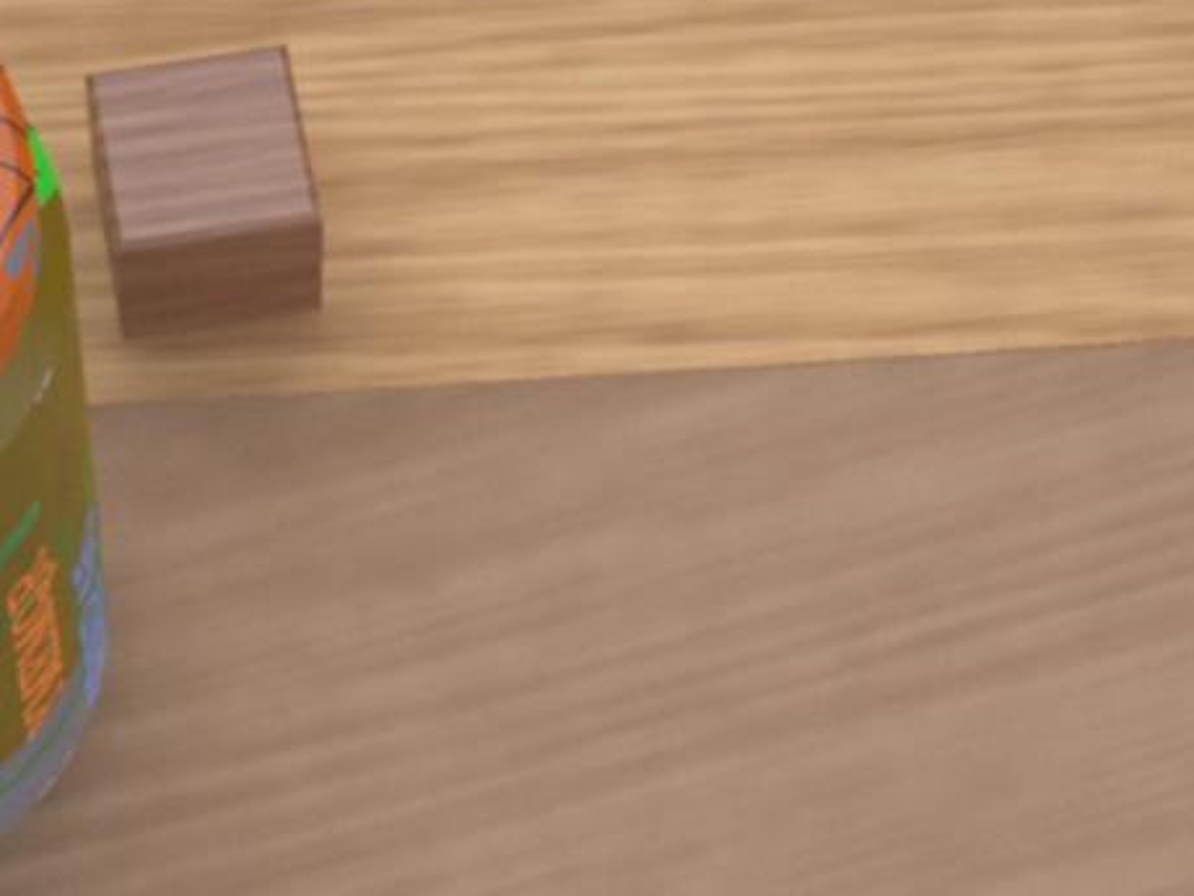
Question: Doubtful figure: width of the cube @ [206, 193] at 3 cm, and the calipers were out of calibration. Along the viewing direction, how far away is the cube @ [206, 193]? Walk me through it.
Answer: True size ≈ 3.0 cm
Edge pixels: (99, 209), (311, 175)
Size in the image = √((311 - 99)² + (209 - 175)²) = 215 px
Focal length ≈ 4250 px
Depth = focal length · true size / size in the image = 4250 · 3.0 / 215 = 59.3 cm
